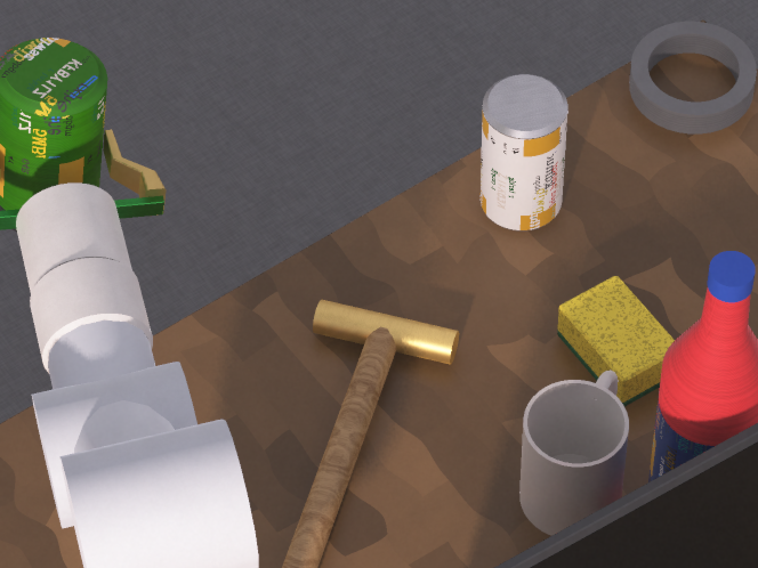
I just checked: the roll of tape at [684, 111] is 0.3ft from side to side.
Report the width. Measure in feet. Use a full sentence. The physical width of the roll of tape at [684, 111] comes out to 0.3ft.
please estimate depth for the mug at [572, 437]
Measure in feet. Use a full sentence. The distance from the camera to the mug at [572, 437] is 5.9ft.
